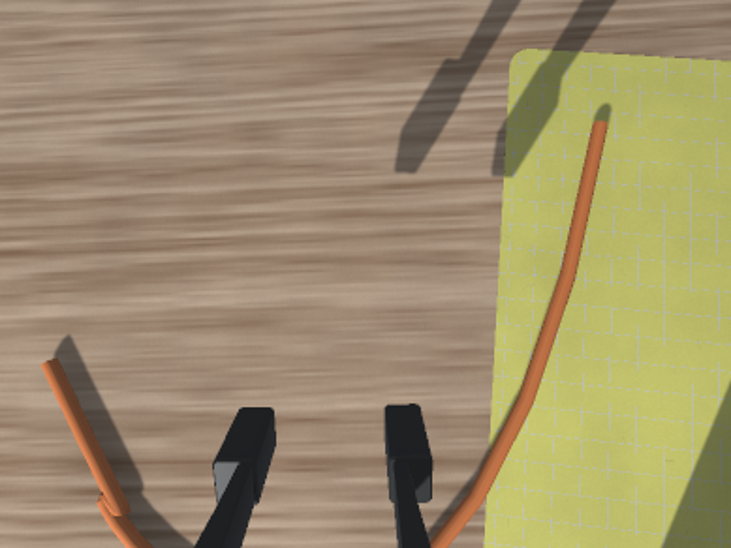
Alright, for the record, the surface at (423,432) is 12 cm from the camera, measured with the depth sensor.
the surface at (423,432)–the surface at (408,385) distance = 7.5 cm
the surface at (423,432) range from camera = 12 cm
